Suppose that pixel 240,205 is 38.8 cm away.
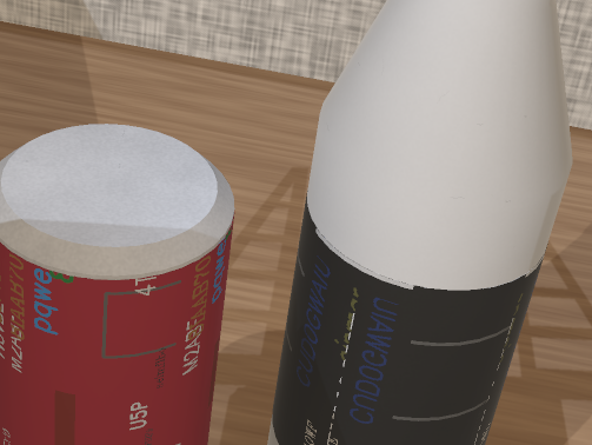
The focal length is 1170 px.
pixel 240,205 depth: 38.8 cm.
